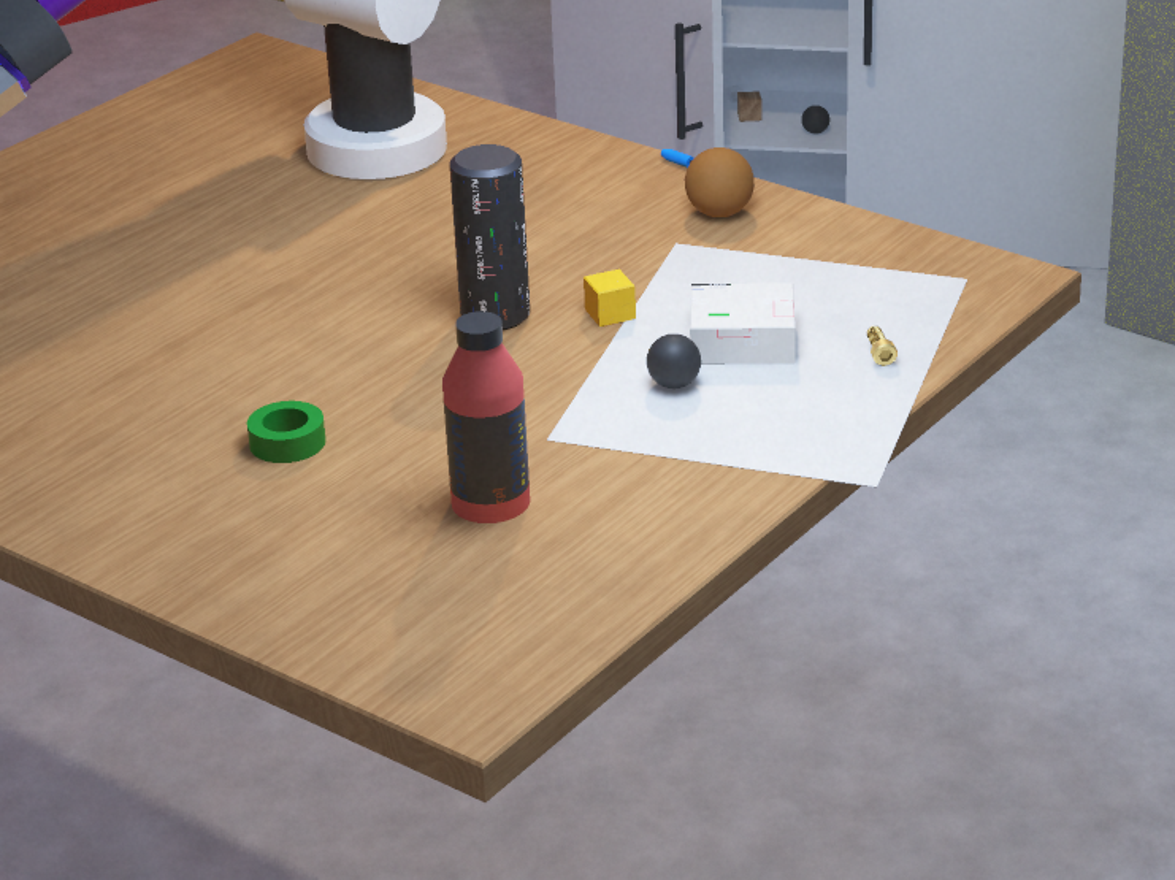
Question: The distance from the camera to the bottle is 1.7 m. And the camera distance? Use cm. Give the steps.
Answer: Depth ≈ 170.0 cm (as stated)
Answer: 170.0 cm
